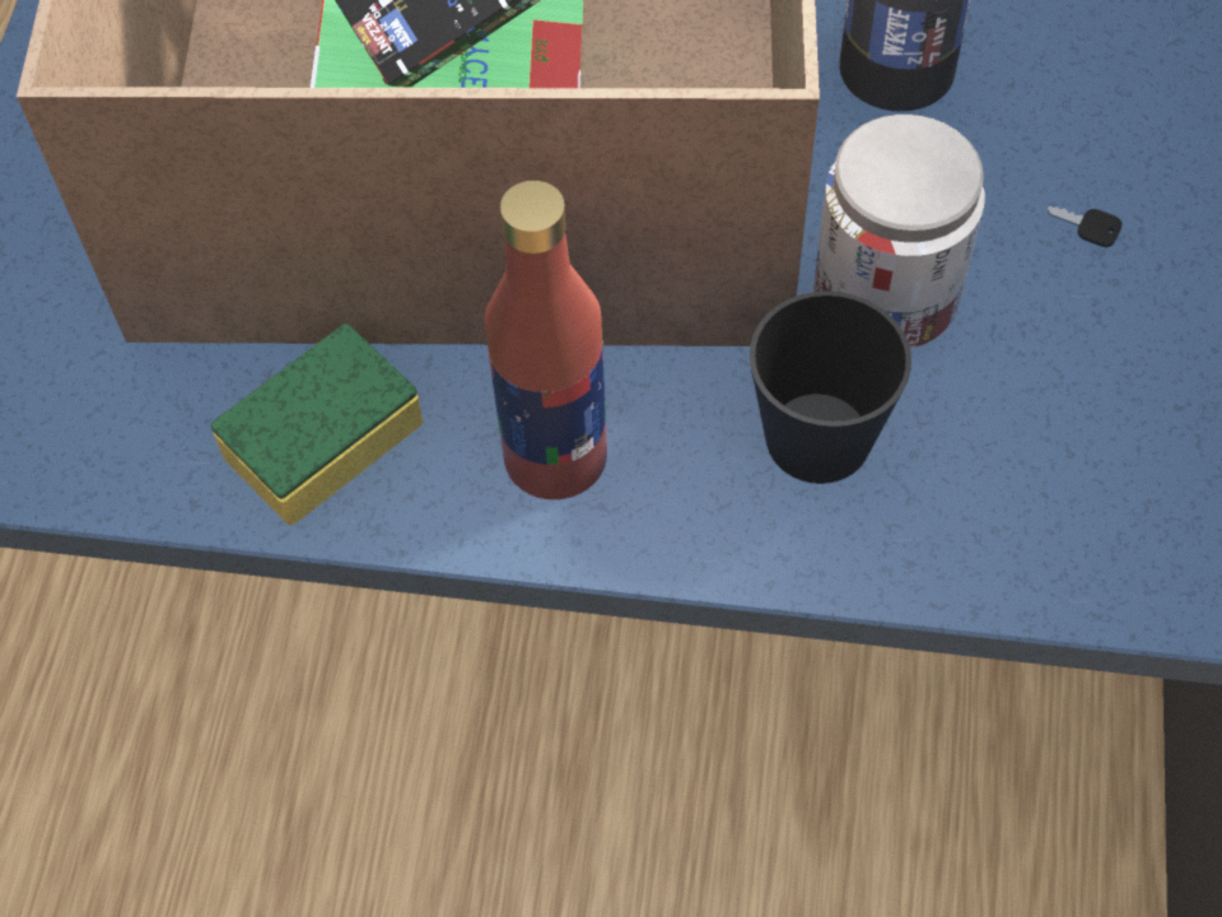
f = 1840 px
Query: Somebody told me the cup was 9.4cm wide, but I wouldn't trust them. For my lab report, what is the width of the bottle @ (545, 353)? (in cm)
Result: 5.8
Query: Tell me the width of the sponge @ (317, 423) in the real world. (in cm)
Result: 7.3
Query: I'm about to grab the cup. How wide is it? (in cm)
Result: 8.5
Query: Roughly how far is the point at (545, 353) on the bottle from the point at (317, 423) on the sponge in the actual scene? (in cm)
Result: 17.4
